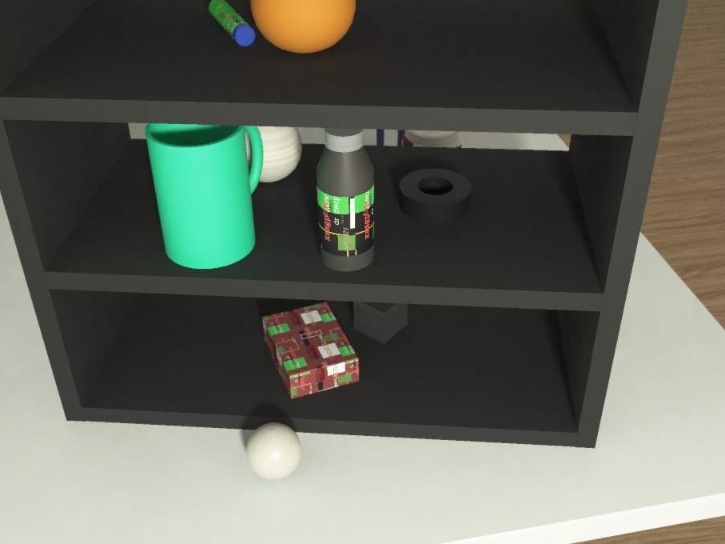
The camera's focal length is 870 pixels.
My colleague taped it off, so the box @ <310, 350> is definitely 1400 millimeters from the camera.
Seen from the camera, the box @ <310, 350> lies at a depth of 1400 millimeters.
